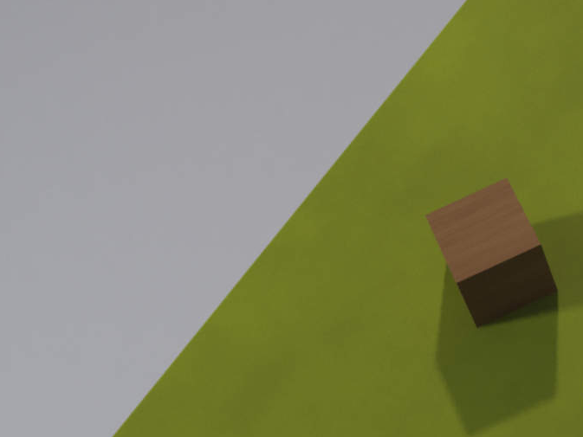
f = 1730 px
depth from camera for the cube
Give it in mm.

619 millimeters

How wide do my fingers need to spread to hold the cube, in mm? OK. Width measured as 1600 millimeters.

It looks closer to 33 millimeters, so I'd double-check that 1600 millimeters.

